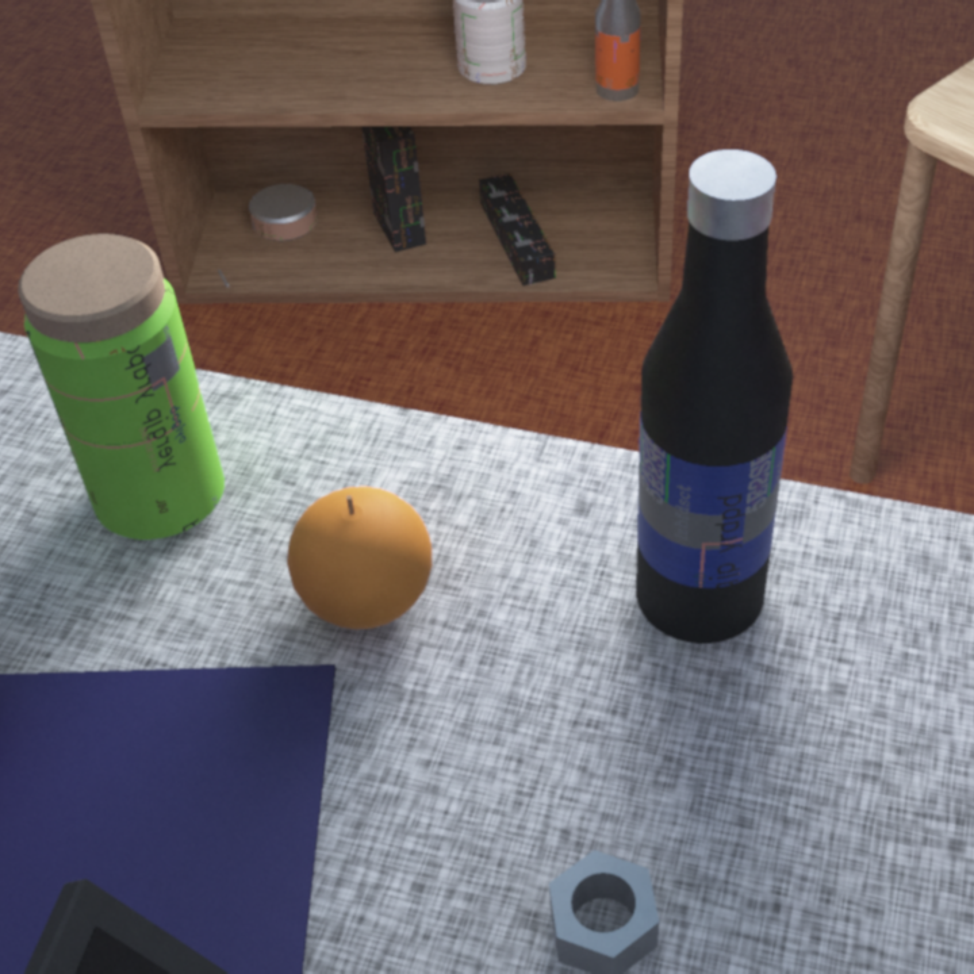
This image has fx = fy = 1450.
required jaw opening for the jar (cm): 6.2
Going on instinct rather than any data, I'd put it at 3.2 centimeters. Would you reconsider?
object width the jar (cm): 6.2
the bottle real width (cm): 5.7
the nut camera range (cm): 56.1
